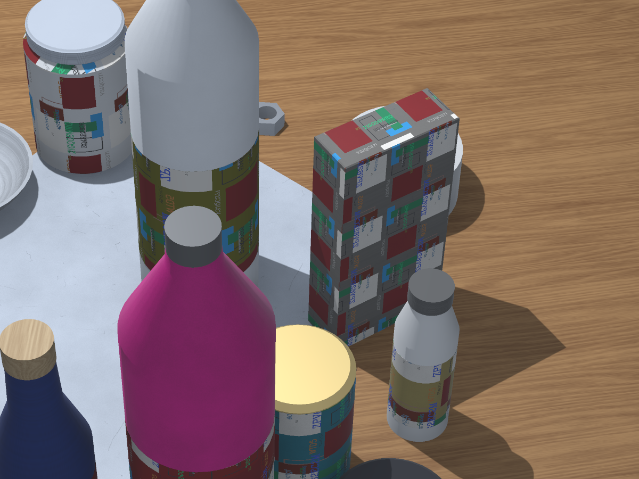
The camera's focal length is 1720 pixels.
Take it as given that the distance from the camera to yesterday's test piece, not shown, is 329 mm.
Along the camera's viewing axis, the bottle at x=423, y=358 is 1128 mm out.
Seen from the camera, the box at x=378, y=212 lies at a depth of 1164 mm.
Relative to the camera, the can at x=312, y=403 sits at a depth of 1074 mm.
